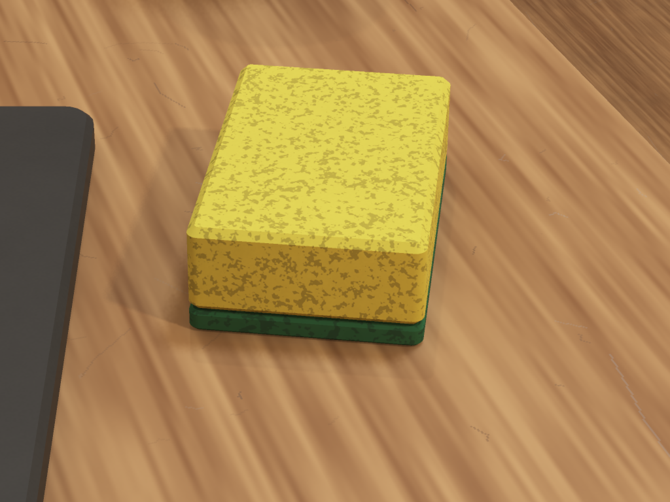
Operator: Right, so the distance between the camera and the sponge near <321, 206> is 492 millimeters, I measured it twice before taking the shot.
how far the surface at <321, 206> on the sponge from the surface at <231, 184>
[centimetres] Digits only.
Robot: 2.5
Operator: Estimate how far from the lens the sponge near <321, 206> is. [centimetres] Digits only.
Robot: 49.2
